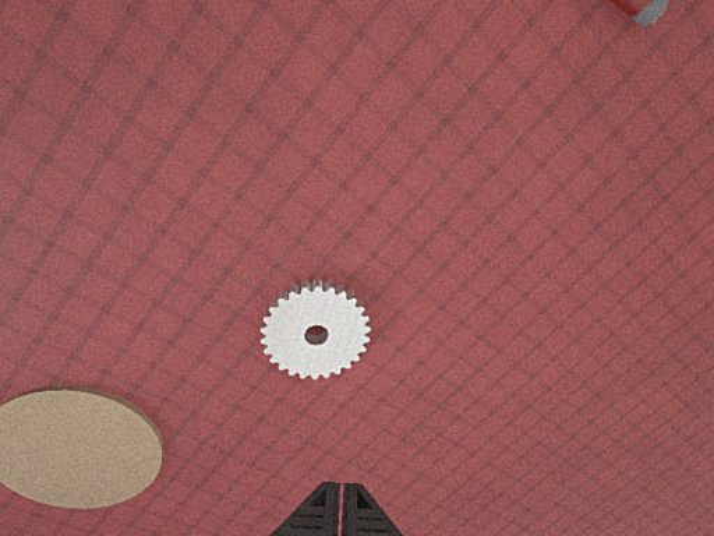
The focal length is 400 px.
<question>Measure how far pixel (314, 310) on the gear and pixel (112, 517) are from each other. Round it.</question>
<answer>0.2 m.</answer>
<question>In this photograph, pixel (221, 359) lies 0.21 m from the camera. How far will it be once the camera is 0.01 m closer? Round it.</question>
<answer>0.2 m.</answer>
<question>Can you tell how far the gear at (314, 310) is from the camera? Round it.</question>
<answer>0.19 m.</answer>
